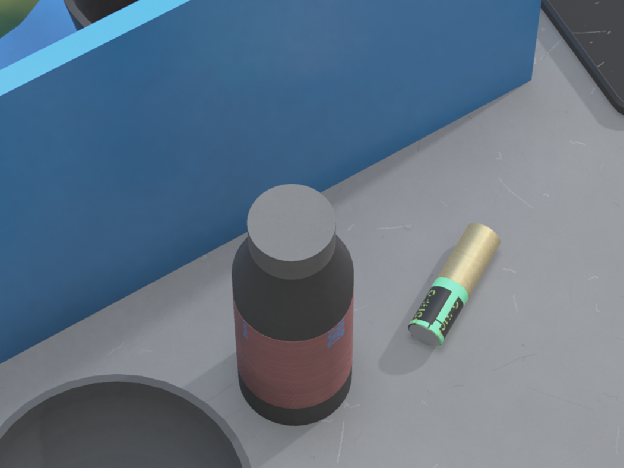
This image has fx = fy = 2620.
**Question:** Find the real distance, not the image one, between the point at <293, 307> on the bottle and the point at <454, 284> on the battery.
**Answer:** A string stretched from the point at <293, 307> on the bottle to the point at <454, 284> on the battery would measure 0.107 m.

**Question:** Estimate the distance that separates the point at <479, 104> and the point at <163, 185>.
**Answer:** Taking depth into account, the point at <479, 104> and the point at <163, 185> are 0.154 m apart.

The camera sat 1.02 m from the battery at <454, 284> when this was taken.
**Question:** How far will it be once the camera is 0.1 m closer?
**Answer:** That comes to 0.92 m.

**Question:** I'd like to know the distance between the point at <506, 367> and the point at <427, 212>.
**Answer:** The point at <506, 367> and the point at <427, 212> are 0.075 m apart.

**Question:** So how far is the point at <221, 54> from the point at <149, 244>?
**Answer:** Taking depth into account, the point at <221, 54> and the point at <149, 244> are 0.11 m apart.

